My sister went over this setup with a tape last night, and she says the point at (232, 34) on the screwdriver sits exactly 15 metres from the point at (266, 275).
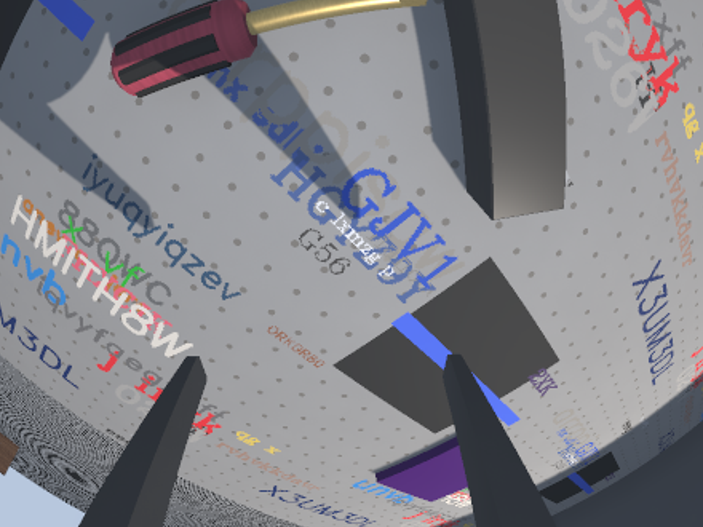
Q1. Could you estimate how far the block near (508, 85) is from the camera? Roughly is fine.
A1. Its depth is about 0.1 metres.

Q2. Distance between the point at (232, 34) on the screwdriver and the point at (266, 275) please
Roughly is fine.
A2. That 15 metres doesn't fit this picture. I'd estimate 0.11 metres.

